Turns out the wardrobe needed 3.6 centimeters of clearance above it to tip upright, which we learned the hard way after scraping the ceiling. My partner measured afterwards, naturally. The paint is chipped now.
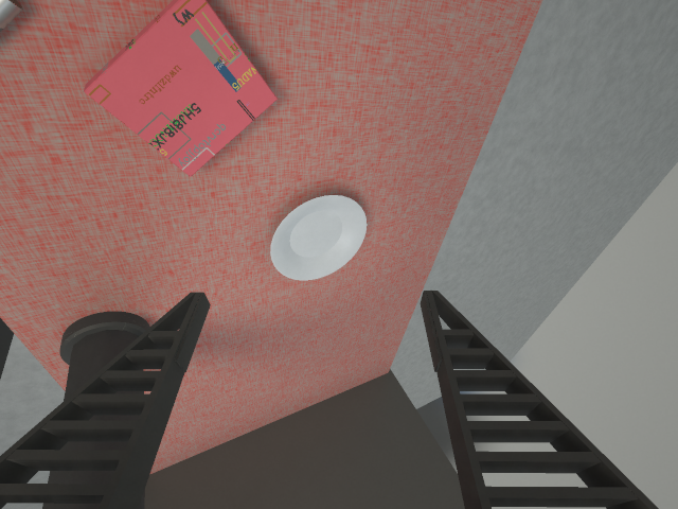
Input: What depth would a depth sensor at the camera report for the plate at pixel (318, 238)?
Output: 44.6 centimeters
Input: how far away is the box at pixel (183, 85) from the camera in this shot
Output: 25.1 centimeters
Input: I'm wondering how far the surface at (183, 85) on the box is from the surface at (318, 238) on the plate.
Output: 24.3 centimeters
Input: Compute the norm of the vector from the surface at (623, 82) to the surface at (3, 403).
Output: 370.5 centimeters
